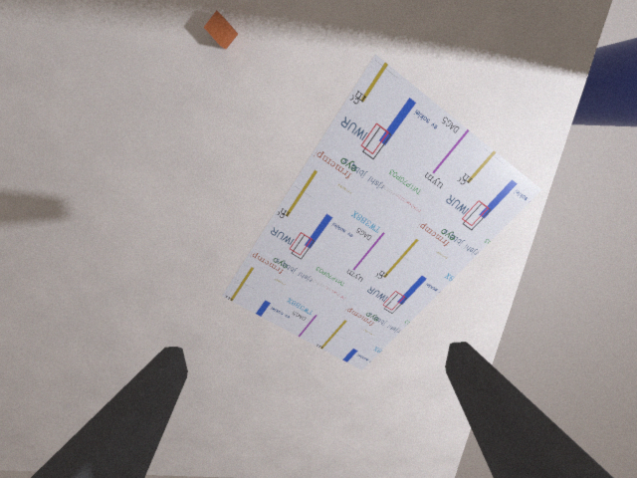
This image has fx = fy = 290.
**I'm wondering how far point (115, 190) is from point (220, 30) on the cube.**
0.188 m.

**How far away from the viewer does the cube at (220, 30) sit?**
0.227 m.

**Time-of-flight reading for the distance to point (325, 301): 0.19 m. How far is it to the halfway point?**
0.095 m.

